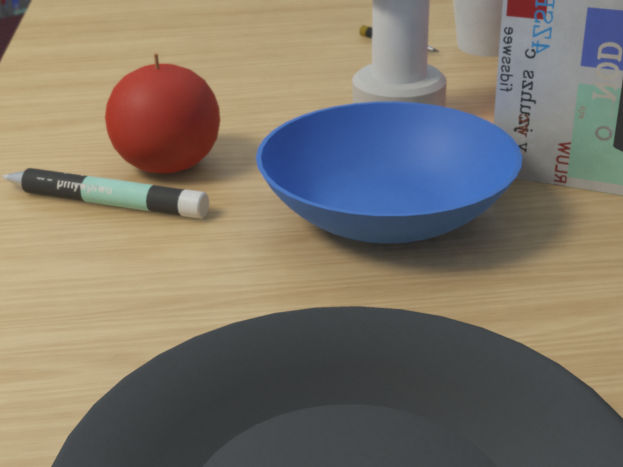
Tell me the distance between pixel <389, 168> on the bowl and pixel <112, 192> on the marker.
18 cm
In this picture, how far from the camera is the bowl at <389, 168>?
63 cm
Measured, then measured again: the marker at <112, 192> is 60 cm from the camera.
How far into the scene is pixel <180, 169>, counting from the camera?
63.5 cm
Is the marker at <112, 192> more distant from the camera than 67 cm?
No
